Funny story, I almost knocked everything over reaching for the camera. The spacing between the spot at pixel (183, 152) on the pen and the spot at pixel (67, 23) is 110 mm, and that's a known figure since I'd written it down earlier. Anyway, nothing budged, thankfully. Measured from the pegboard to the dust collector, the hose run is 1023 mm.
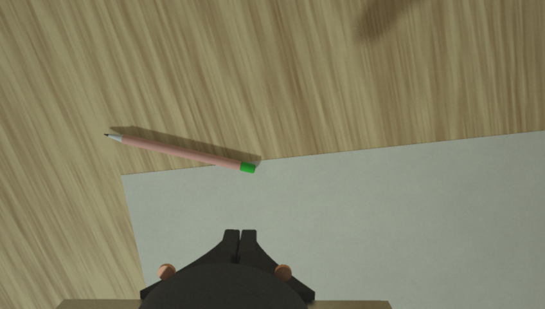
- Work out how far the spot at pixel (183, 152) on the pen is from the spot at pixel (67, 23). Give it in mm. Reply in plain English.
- Straight line: 110 millimetres.
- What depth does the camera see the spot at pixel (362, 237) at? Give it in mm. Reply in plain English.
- The camera is 247 millimetres from the spot at pixel (362, 237).
